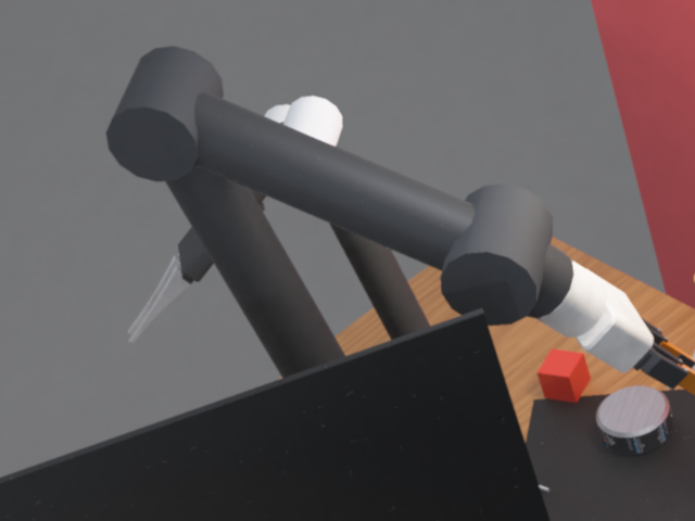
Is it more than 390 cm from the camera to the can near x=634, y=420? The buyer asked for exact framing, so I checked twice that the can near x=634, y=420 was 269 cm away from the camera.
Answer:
nope
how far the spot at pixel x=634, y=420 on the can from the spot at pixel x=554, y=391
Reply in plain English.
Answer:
14 cm
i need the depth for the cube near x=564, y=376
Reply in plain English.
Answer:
277 cm.
